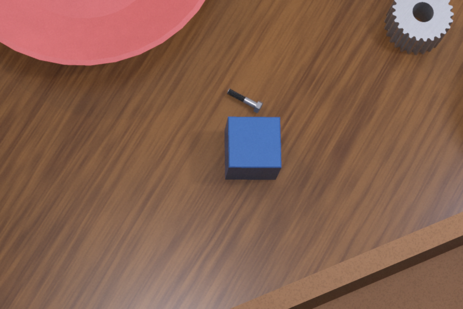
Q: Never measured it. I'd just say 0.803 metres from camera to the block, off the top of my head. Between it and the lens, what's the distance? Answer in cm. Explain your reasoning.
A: Real size ≈ 3.0 cm
Edge pixels: (224, 148), (280, 148)
Size in pixels = 280 - 224 = 56 px
Focal length ≈ 1160 px
Distance = focal length * real size / size in pixels = 1160 * 3.0 / 56 = 62.1 cm
